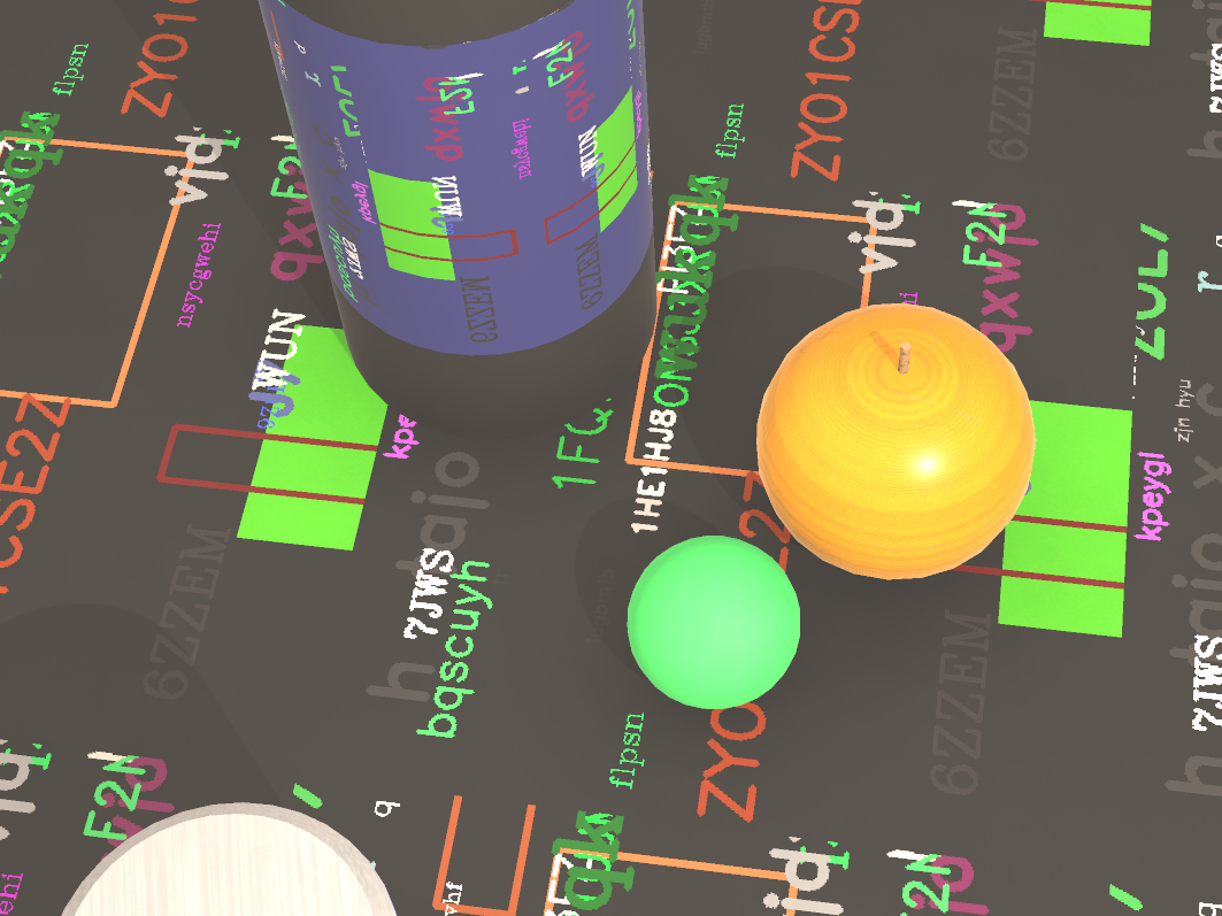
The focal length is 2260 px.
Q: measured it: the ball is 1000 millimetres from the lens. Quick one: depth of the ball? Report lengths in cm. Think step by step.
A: Distance ≈ 100.0 cm, as given
So the depth is 100.0 cm.
